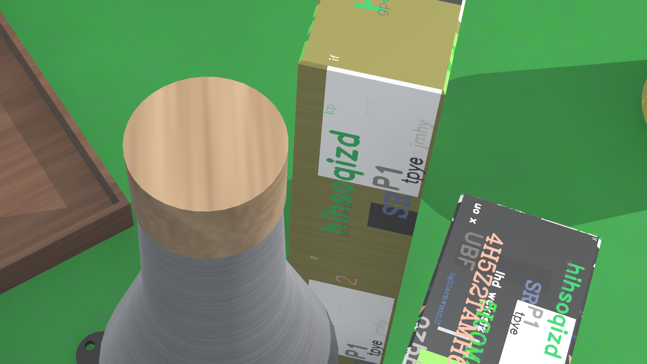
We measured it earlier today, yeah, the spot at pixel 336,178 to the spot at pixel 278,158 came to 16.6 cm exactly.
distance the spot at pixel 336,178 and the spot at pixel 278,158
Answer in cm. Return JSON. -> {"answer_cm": 16.6}
